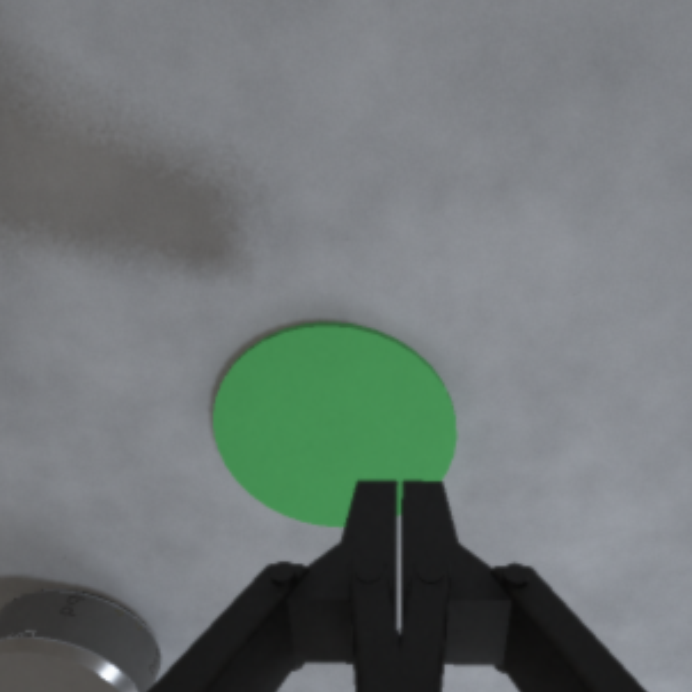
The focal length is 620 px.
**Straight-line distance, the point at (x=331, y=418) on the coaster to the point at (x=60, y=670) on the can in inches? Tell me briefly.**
My estimate is 6.9 inches.

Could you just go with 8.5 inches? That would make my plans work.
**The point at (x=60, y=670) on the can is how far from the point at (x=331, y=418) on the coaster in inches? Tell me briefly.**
Estimated: 6.9 inches.

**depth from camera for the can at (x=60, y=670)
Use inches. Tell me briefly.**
Maybe 11.2 inches.

